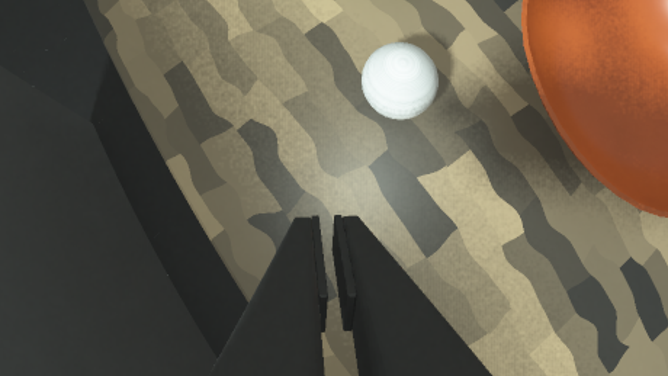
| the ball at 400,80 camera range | 0.191 m |
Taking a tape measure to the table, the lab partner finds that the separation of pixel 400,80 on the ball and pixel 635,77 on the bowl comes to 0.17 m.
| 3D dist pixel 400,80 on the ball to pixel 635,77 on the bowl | 0.17 m |
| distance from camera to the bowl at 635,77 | 0.22 m |
